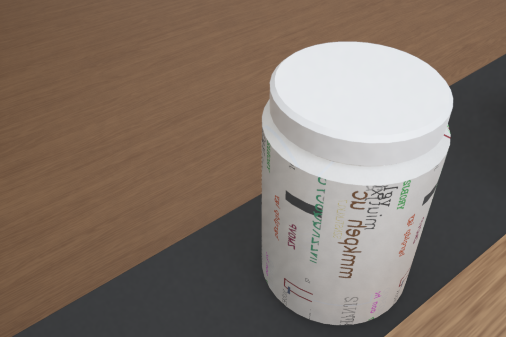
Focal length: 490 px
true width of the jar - 3 inches
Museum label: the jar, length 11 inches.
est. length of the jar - 11 inches
